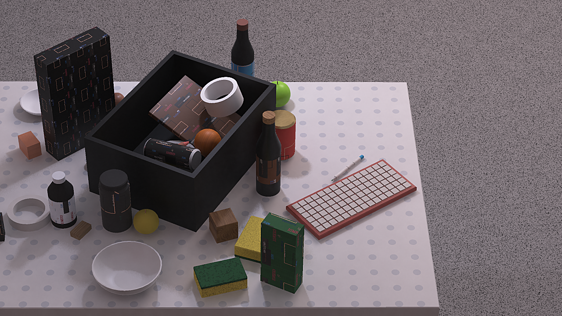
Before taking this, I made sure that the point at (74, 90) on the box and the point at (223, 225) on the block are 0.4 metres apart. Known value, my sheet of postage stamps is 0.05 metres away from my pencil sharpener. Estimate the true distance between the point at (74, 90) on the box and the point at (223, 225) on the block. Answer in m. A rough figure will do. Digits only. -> 0.4
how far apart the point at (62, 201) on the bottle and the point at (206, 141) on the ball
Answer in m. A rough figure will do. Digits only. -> 0.3
